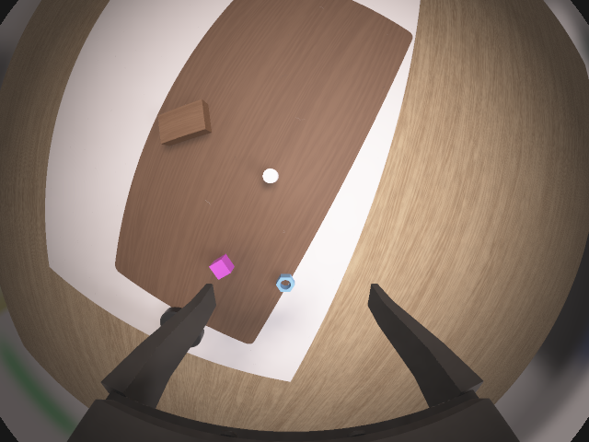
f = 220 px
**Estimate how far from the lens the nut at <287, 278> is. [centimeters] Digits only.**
32.8

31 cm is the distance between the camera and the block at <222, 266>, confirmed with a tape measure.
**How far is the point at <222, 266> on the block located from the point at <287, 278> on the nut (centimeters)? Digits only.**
10

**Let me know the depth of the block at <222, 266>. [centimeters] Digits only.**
31

